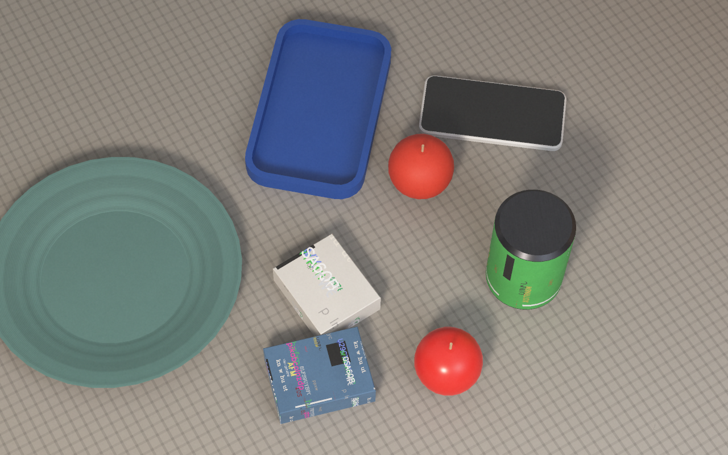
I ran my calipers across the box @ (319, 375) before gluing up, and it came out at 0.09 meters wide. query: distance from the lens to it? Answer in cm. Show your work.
True size = 9.0 cm (given)
Opposite edges: (271, 386), (367, 363)
Size in pixels = √((367 − 271)² + (386 − 363)²) = 99 px
Focal length ≈ 1580 px
Distance = focal length × true size / size in pixels = 1580 × 9.0 / 99 = 143.6 cm
